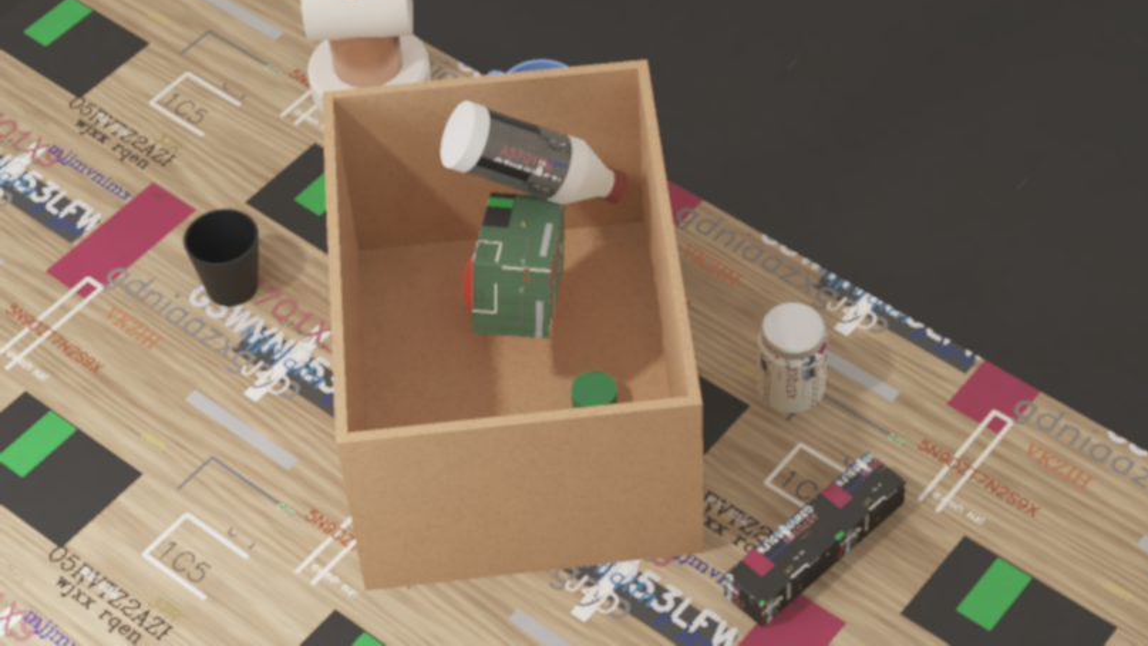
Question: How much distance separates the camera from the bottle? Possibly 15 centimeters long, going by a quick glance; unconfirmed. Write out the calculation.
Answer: Actual size ≈ 17.6 cm
Endpoints: (445, 130), (625, 189)
Size in pixels = √((625 − 445)² + (189 − 130)²) = 189 px
Focal length ≈ 2520 px
Distance = focal length × actual size / size in pixels = 2520 × 17.6 / 189 = 234.7 cm
